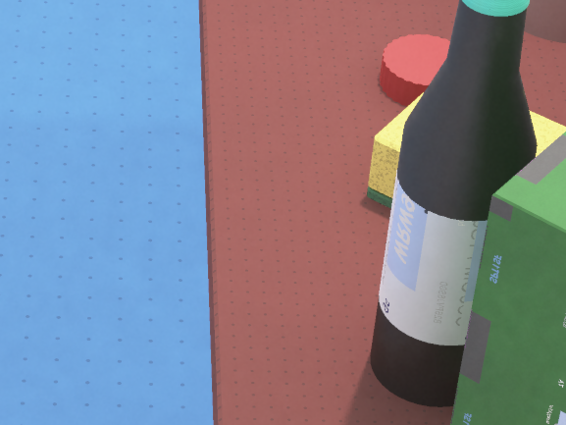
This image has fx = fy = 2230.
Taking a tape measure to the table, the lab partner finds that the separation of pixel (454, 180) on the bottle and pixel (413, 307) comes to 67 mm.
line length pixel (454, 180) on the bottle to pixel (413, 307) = 67 mm.
